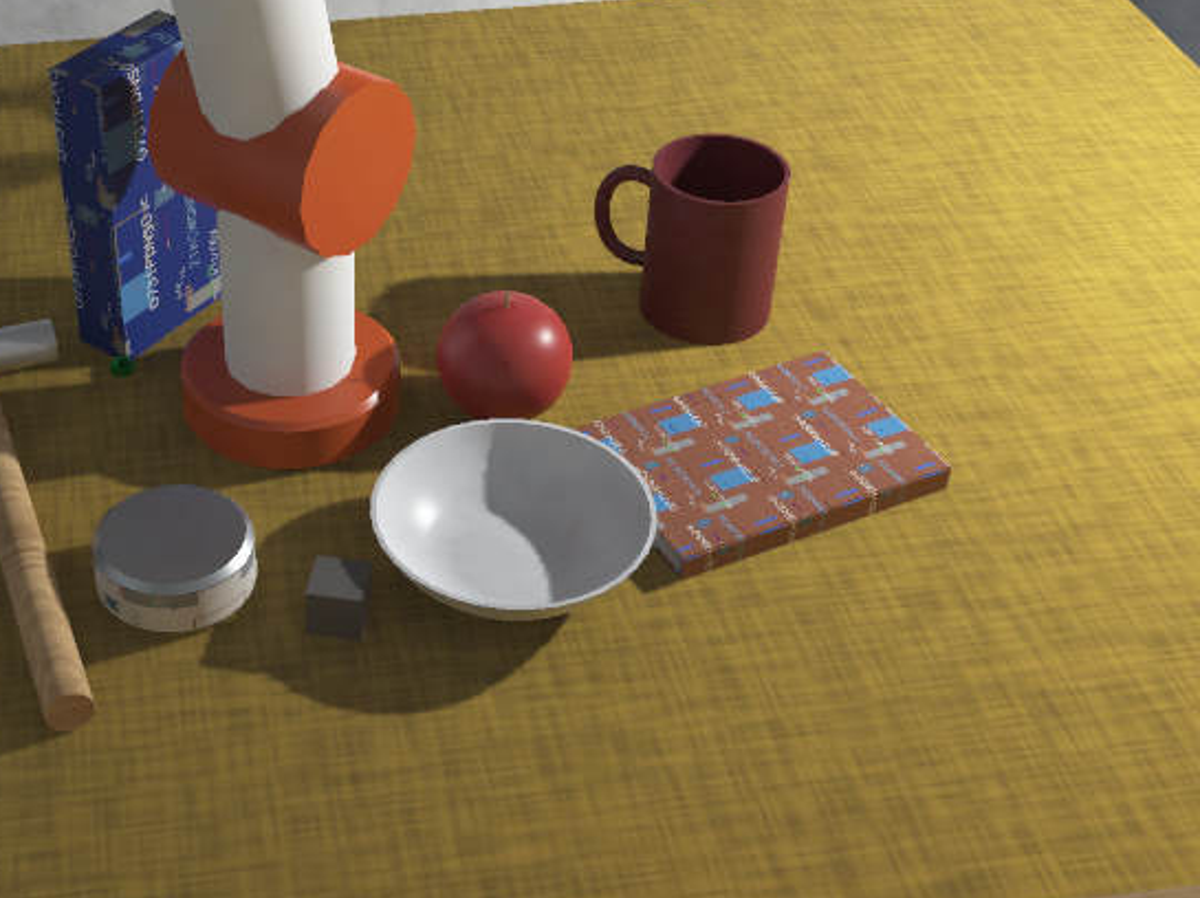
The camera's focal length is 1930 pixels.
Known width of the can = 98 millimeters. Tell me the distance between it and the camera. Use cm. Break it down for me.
Actual size: about 9.8 cm (as stated)
Opposite edges: (93, 559), (254, 559)
Size in the image = 254 - 93 = 161 px
Depth = focal length * actual size / size in the image = 1930 * 9.8 / 161 = 117.5 cm
